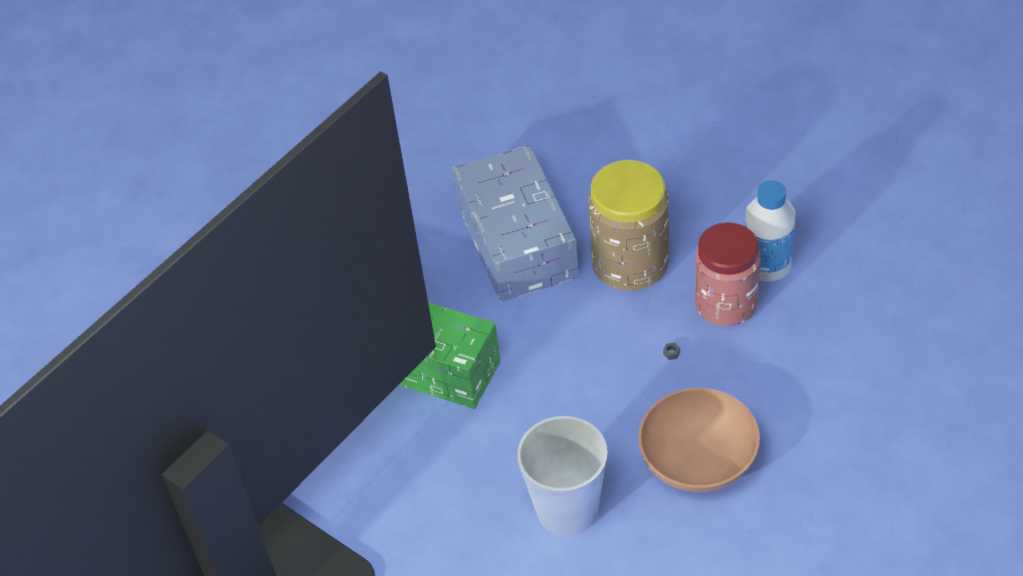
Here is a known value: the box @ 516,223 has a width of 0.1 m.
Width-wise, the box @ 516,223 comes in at 0.1 m.
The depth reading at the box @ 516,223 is 1.94 m.
